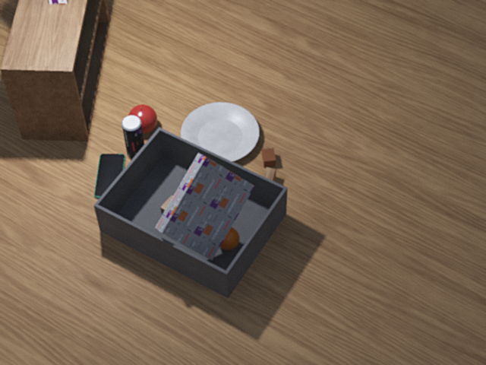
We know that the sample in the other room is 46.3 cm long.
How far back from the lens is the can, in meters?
2.55 m
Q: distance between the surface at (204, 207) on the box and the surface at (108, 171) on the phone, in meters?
0.39 m
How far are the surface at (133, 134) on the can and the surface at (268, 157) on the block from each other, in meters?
0.38 m
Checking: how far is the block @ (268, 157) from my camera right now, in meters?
2.61 m
